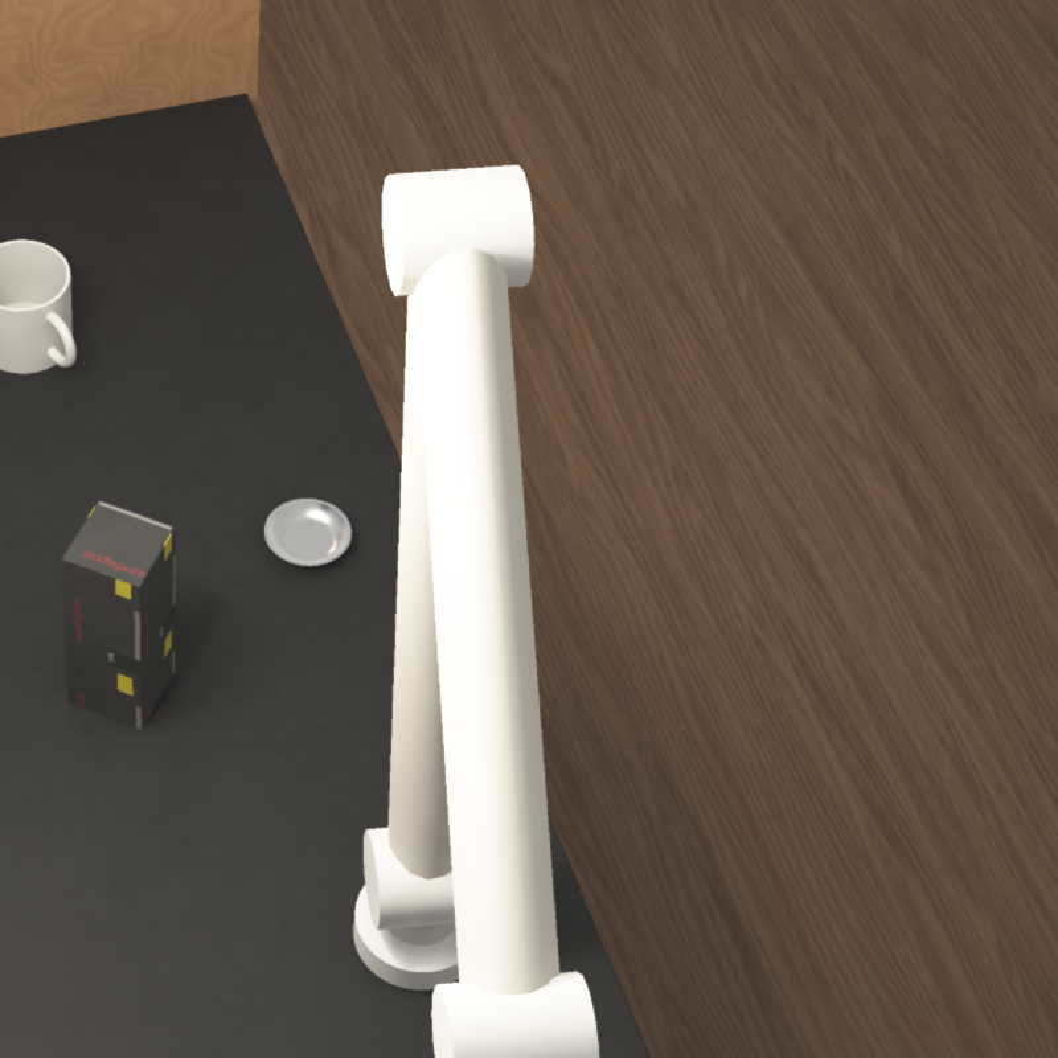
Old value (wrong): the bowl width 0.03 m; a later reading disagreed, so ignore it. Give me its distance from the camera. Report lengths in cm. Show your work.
Real size ≈ 7.6 cm
Edges: (265, 532), (351, 532)
Size in pixels = 351 − 265 = 86 px
Focal length ≈ 2880 px
Distance = focal length × real size ÷ size in pixels = 2880 × 7.6 ÷ 86 = 254.5 cm
